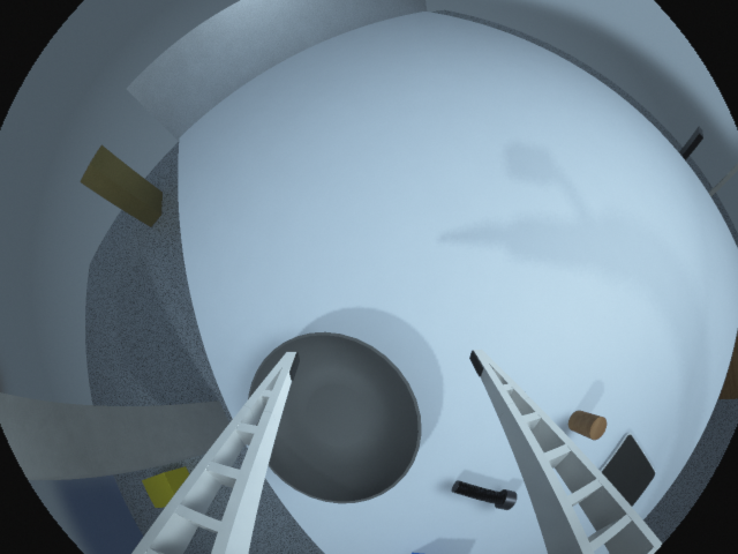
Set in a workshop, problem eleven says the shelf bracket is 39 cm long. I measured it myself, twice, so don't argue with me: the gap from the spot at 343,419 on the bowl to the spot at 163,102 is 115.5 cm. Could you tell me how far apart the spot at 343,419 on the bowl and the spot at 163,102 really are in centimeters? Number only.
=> 115.5
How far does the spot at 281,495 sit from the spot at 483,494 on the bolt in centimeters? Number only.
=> 28.1
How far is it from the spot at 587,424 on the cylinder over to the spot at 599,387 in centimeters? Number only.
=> 7.6
